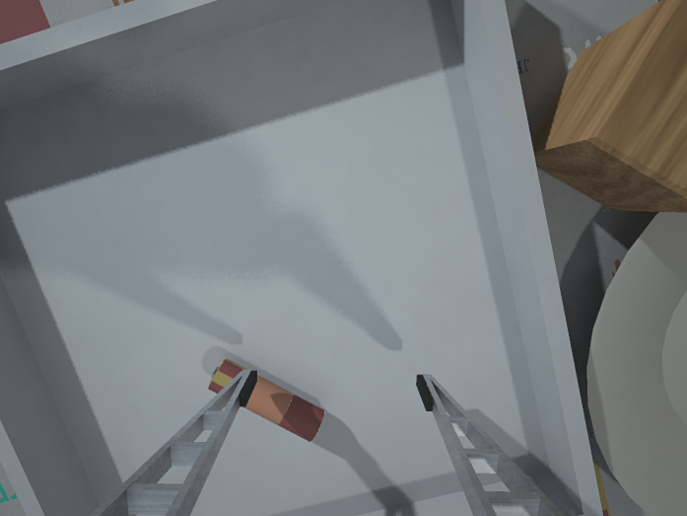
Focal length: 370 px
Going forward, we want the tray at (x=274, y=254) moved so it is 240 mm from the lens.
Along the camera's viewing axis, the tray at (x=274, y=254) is 158 mm out.
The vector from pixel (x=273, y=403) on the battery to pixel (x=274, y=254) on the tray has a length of 63 mm.
